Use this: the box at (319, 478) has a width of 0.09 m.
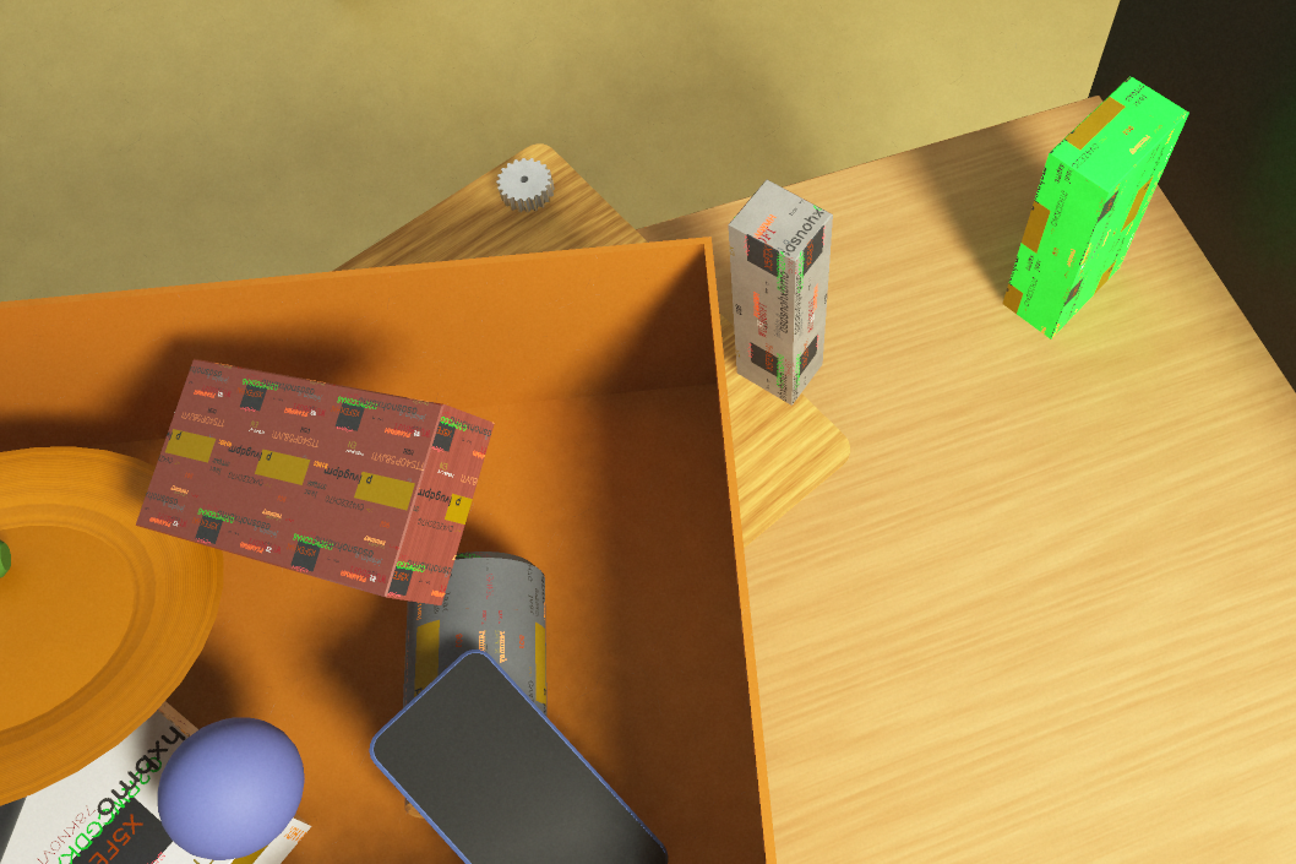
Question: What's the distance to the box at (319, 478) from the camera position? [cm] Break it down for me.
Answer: True size = 9.0 cm, as given
Opposite edges: (287, 569), (340, 386)
Size in pixels = sqrt((340 - 287)**2 + (569 - 386)**2) = 191 px
Focal length ~ 1190 px
Distance = focal length * true size / size in pixels = 1190 * 9.0 / 191 = 56.1 cm
